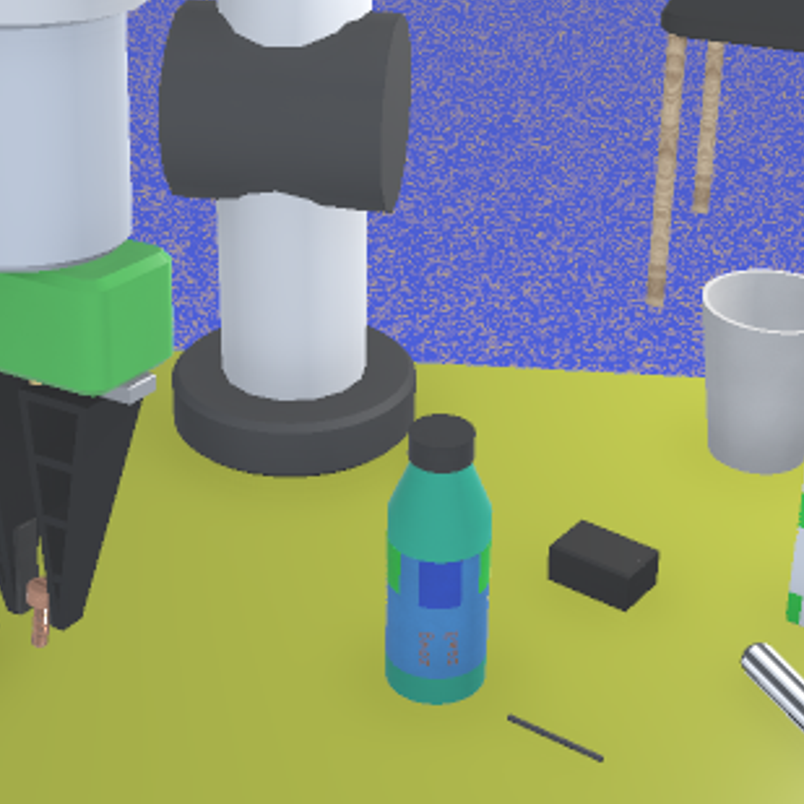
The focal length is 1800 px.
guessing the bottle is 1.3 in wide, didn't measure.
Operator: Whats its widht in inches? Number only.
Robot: 1.8
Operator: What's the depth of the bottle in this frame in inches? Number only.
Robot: 31.7
